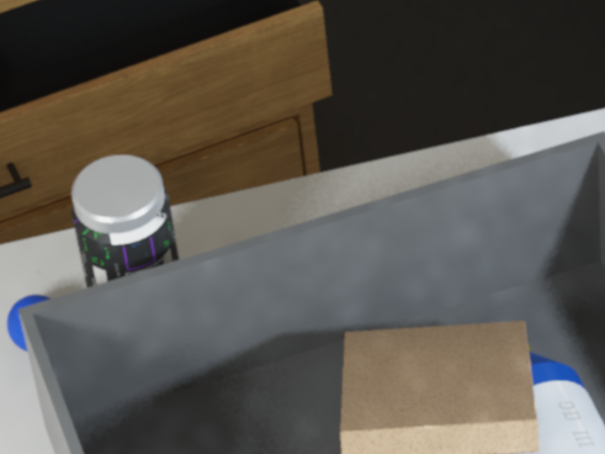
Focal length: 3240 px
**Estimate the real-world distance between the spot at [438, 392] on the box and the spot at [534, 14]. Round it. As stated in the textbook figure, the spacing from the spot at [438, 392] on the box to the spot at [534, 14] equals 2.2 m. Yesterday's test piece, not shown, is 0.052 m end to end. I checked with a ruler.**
2.2 m

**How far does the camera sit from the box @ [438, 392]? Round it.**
2.4 m

